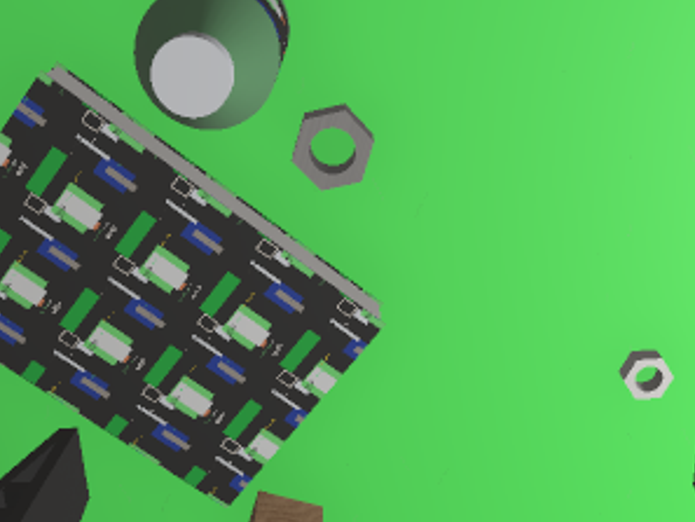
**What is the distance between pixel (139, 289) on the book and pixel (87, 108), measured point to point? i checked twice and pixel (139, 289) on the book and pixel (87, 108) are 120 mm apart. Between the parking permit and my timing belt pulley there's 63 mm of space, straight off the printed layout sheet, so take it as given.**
120 mm

